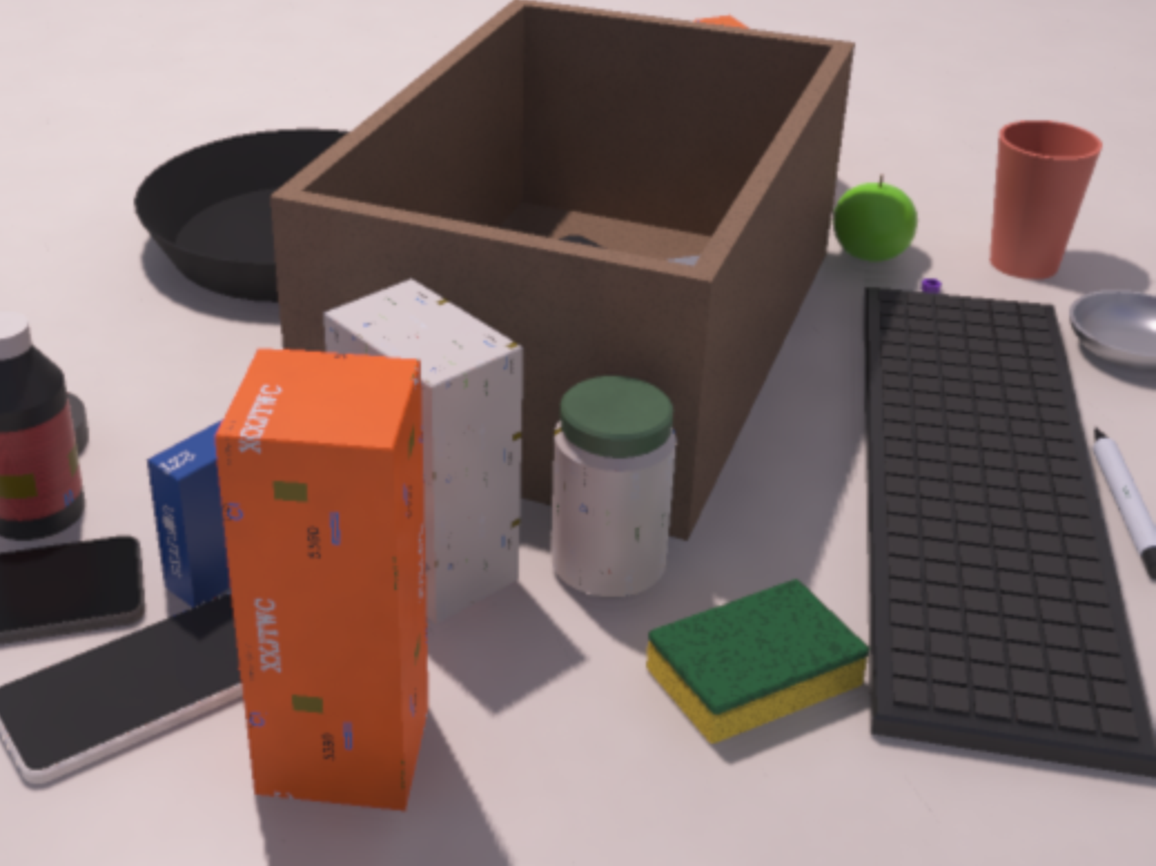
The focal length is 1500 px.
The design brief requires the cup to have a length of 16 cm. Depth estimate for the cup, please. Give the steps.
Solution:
Actual size ≈ 11.9 cm
Edge pixels: (1038, 280), (1051, 120)
Size in pixels = √((1051 - 1038)² + (280 - 120)²) = 161 px
Depth = focal length · actual size / size in pixels = 1500 · 11.9 / 161 = 110.9 cm
